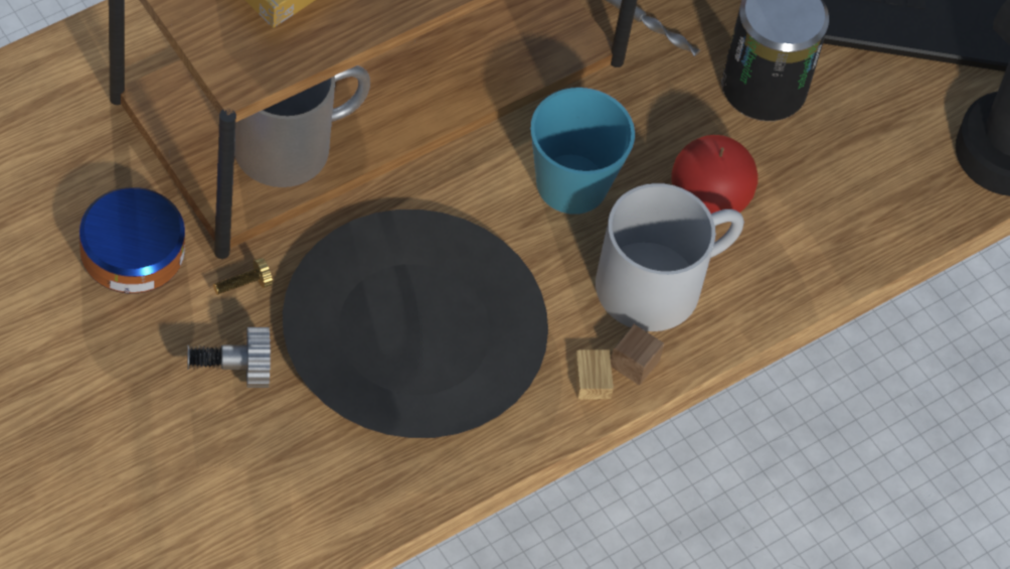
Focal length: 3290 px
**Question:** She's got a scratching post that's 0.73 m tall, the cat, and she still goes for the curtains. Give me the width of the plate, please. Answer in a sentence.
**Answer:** The width across the plate works out to 0.21 m.

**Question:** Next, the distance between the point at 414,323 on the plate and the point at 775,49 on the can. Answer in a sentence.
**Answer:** The direct distance between the point at 414,323 on the plate and the point at 775,49 on the can works out to 0.37 m.

